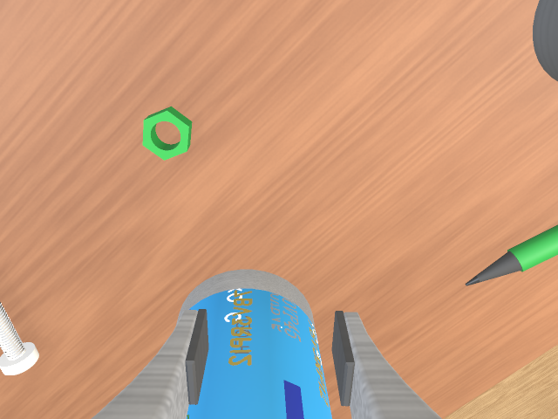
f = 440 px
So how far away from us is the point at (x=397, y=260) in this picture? Somewhere near 19.4 centimeters.
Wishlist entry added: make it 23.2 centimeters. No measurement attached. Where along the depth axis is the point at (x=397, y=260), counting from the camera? Its depth is about 19.4 centimeters.
